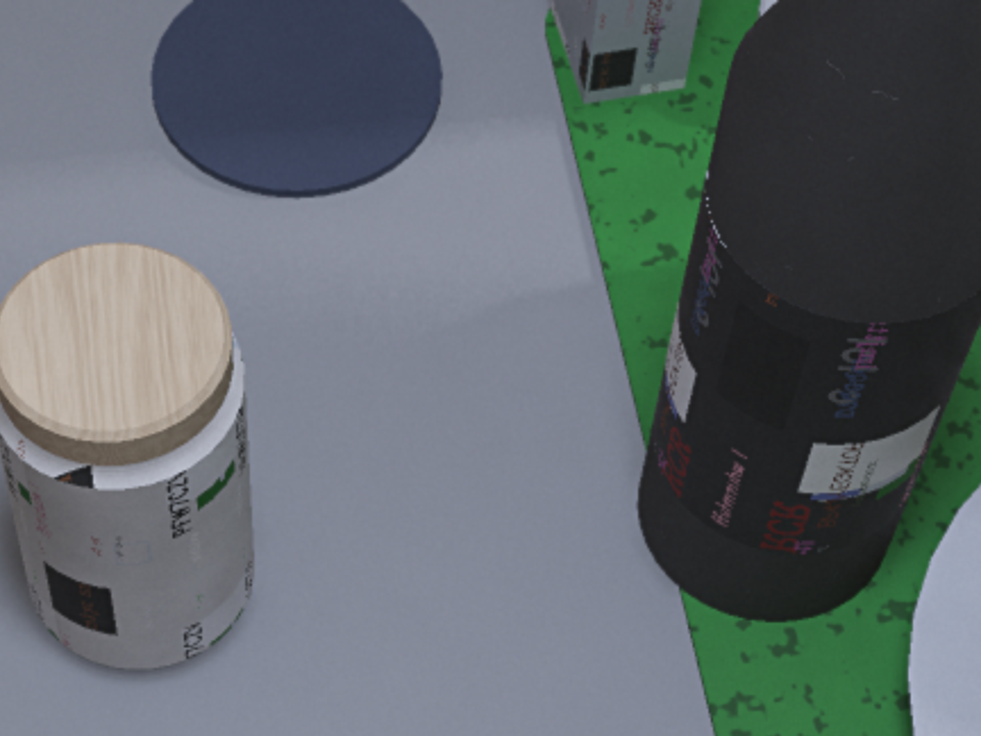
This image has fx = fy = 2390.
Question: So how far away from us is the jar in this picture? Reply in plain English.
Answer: The camera is 59.1 centimeters from the jar.

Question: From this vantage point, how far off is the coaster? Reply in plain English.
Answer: Around 79.7 centimeters.

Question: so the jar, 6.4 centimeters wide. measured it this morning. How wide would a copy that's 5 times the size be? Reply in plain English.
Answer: Going by the figure you gave, it's 32 centimeters.

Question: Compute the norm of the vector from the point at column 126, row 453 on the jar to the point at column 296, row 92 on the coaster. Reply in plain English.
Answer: I get 24.7 centimeters.

